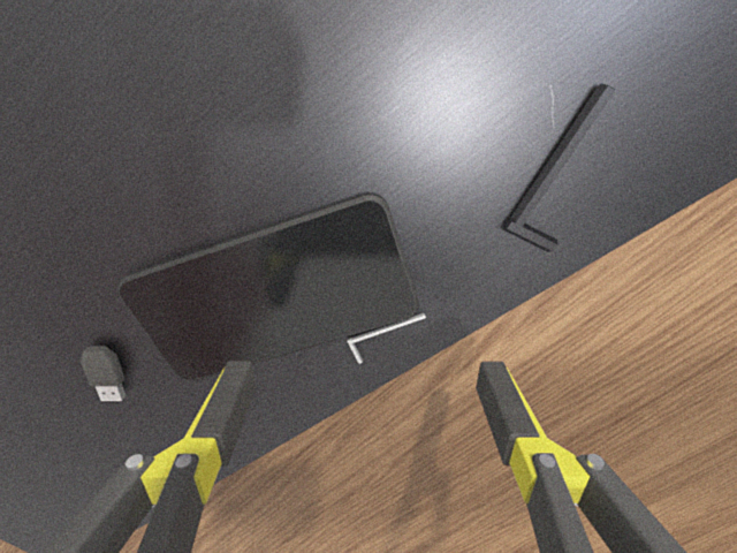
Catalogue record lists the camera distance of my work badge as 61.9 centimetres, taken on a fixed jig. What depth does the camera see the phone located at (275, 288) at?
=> 18.3 centimetres.
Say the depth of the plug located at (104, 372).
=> 20.5 centimetres.
